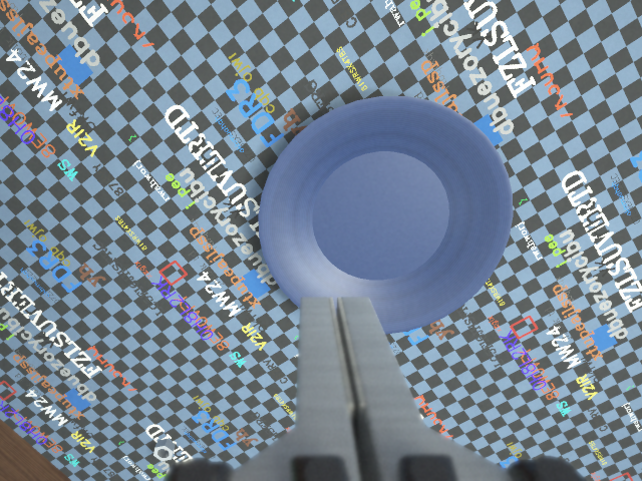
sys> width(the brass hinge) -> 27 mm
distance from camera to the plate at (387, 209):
334 mm
